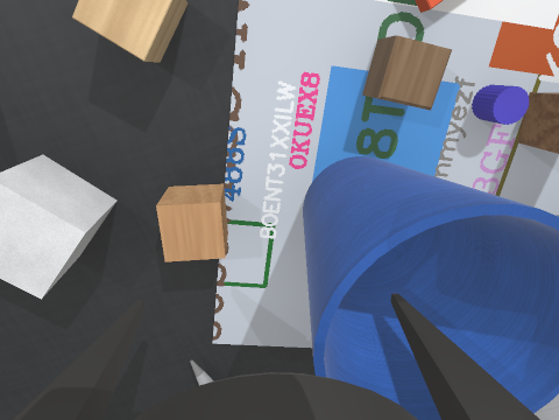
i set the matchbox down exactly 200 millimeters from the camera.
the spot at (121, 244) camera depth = 200 millimeters.
